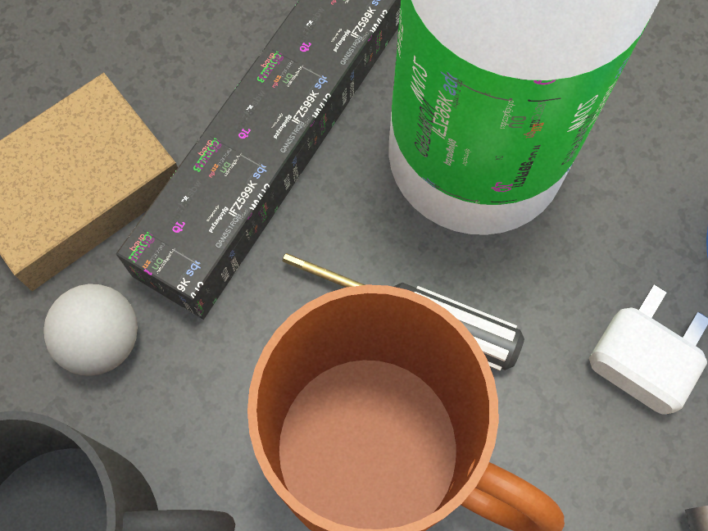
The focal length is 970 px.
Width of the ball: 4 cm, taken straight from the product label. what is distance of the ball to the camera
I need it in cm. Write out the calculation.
Actual size ≈ 4.0 cm, as given
Endpoints: (43, 329), (137, 329)
Size in pixels = 137 − 43 = 94 px
Depth = focal length × actual size ÷ size in pixels = 970 × 4.0 ÷ 94 = 41.3 cm
